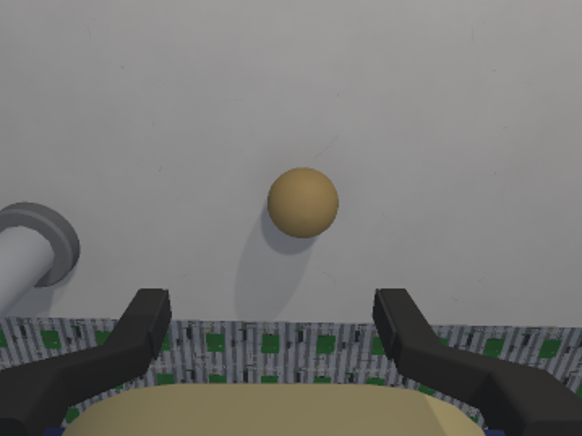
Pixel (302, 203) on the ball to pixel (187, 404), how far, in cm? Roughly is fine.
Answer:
26 cm.
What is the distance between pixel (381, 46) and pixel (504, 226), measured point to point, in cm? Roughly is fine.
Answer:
22 cm.
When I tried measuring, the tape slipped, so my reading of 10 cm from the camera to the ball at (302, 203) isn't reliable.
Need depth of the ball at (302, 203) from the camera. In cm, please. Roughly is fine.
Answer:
31 cm.
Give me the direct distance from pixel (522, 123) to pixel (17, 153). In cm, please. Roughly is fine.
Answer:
46 cm.
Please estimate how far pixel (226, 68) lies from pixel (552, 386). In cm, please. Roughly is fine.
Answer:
31 cm.
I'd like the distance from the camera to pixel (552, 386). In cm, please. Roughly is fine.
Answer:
8 cm.
